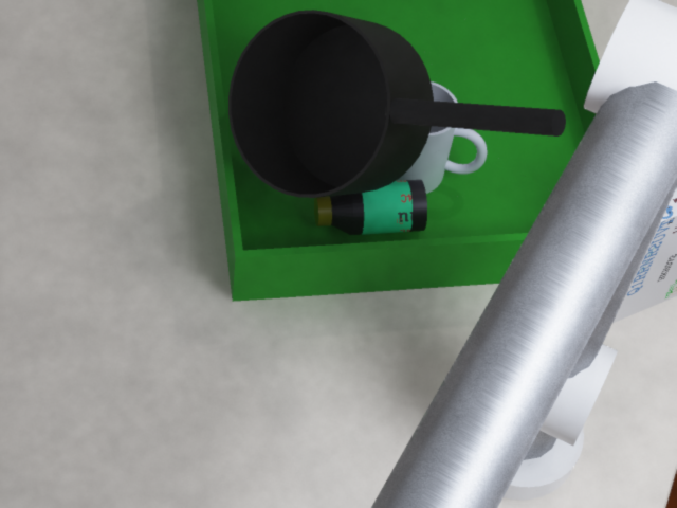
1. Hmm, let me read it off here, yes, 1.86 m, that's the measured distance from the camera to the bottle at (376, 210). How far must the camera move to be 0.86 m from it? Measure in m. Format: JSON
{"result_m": 1}
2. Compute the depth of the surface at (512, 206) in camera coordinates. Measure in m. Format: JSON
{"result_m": 1.96}
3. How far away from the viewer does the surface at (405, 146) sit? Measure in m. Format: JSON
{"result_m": 1.76}
